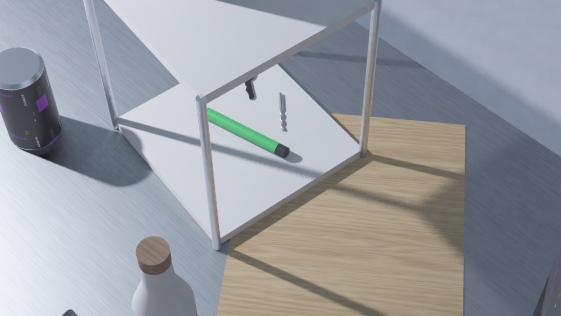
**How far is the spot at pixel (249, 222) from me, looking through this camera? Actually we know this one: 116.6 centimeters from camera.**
116.6 centimeters.

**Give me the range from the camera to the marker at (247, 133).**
Approximately 122 centimeters.

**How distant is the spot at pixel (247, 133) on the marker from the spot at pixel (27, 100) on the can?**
Approximately 26.2 centimeters.

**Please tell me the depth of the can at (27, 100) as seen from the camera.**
Approximately 116.6 centimeters.

